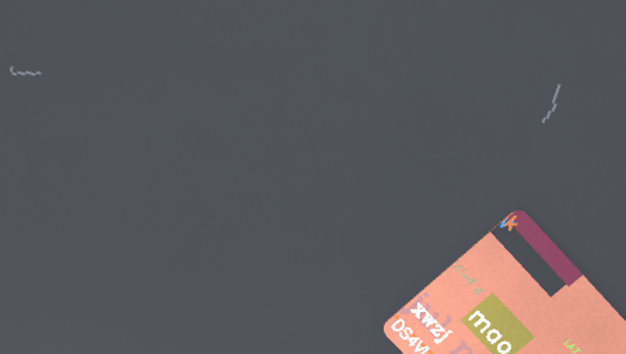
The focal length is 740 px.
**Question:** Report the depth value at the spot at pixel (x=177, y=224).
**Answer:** Roughly 217mm

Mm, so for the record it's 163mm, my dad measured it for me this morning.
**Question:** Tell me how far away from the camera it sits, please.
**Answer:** 163mm

